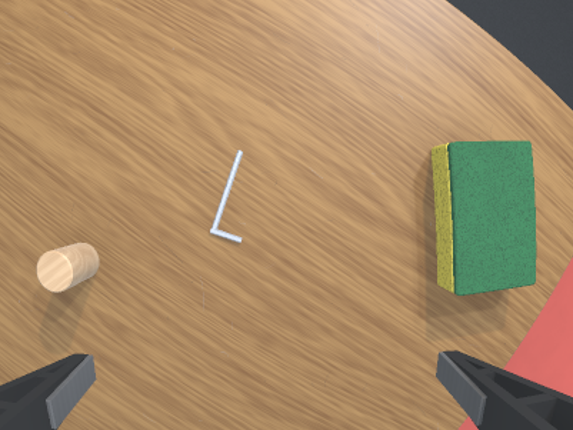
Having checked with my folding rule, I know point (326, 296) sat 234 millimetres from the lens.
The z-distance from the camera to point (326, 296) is 234 millimetres.
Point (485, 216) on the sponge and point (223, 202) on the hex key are 133 millimetres apart.
